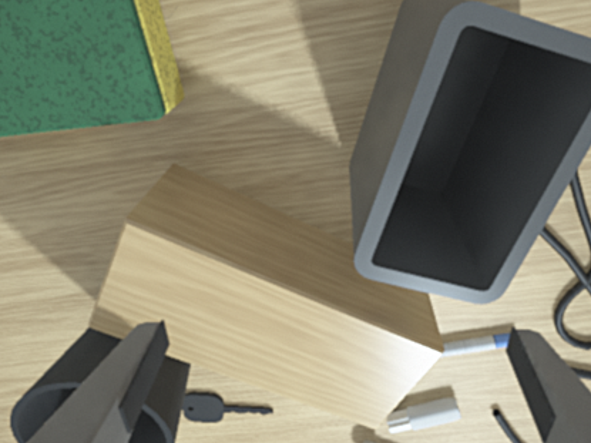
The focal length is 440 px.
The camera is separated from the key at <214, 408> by 12.2 in.
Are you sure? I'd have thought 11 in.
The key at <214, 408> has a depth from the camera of 12.2 in.
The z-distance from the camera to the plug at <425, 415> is 11.3 in.
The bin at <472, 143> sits 7.5 in from the camera.
